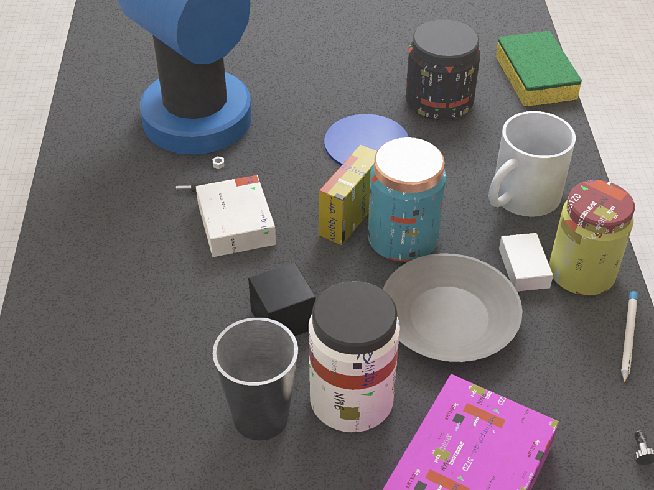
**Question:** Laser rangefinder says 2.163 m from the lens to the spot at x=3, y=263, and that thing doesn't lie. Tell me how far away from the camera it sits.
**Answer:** 2.163 m

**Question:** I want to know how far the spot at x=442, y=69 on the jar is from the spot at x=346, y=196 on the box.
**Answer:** About 0.271 m

